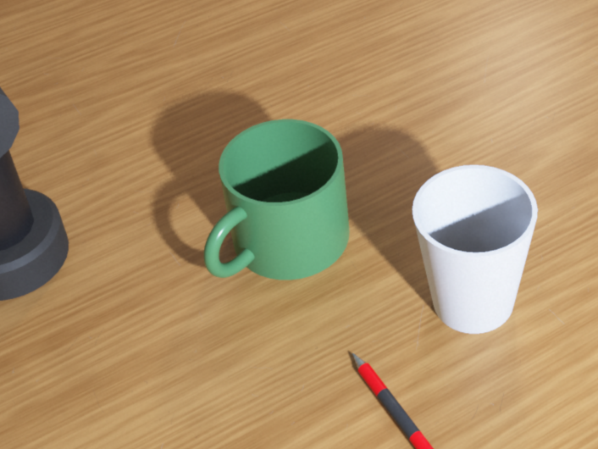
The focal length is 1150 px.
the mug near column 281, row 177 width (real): 8.3 cm.
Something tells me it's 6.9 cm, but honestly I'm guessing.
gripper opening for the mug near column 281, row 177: 8.3 cm.
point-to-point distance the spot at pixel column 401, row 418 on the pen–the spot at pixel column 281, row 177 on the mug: 21.7 cm.
